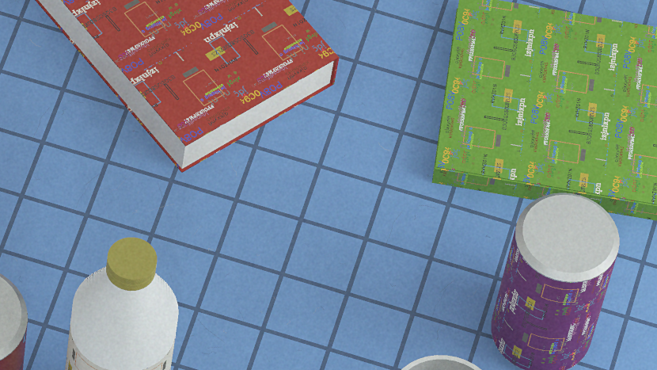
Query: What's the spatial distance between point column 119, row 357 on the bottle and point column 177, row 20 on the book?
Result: 34 centimeters.
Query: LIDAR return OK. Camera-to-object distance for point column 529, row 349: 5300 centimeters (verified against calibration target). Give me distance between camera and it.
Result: I think there's been a mix-up: it looks like 294 centimeters, not 5300 centimeters.
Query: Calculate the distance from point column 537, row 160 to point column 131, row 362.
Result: 38 centimeters.
